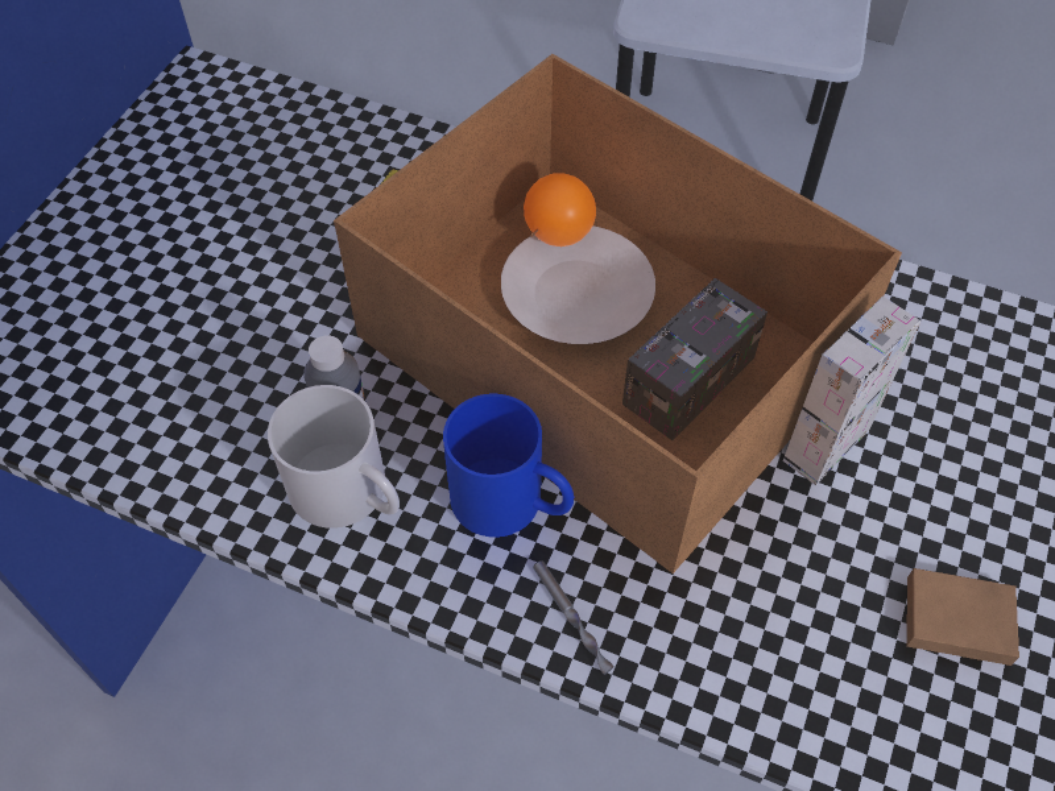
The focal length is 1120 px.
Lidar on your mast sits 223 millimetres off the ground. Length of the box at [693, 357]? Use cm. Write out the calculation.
Distance ≈ 106.3 cm
Edges: (636, 413), (749, 300)
Span in pixels = √((749 − 636)² + (413 − 300)²) = 160 px
Actual span = distance × span in pixels / focal length = 106.3 × 160 / 1120 = 15.2 cm
